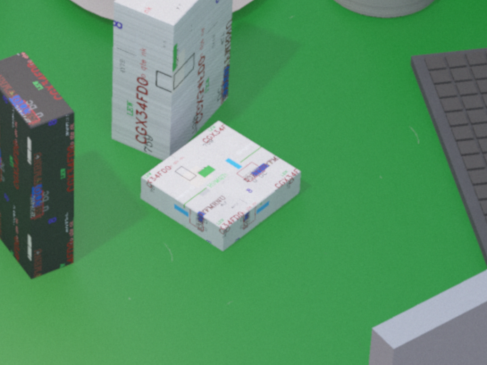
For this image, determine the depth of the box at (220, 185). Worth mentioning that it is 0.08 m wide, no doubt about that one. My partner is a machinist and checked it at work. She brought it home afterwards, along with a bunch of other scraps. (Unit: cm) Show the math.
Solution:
Physical size = 8.0 cm (given)
Opposite edges: (173, 154), (268, 215)
Size in pixels = sqrt((268 - 173)^2 + (215 - 154)^2) = 113 px
Focal length: about 3190 px
Depth = focal length * physical size / size in pixels = 3190 * 8.0 / 113 = 225.8 cm
